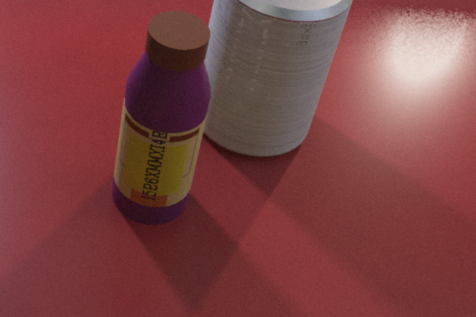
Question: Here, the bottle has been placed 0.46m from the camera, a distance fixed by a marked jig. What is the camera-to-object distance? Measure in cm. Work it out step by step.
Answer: Depth ≈ 46.0 cm, as given
There's nothing to calculate: the depth is 46.0 cm.
